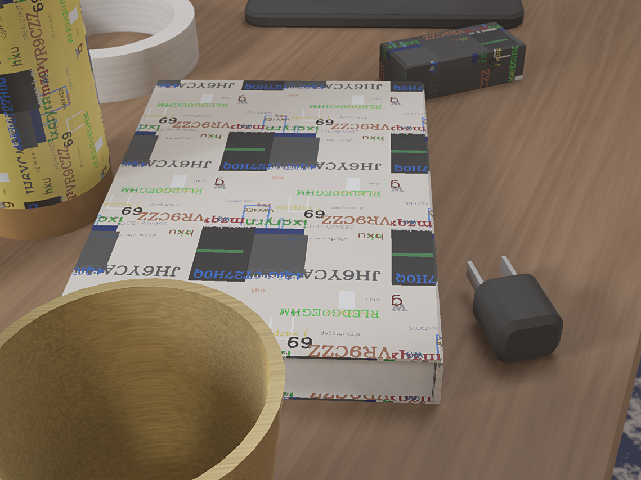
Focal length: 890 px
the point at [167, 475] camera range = 236mm
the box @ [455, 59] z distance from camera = 427mm
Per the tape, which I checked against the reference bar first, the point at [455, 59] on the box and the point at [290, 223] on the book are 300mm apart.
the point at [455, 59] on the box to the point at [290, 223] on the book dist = 300mm
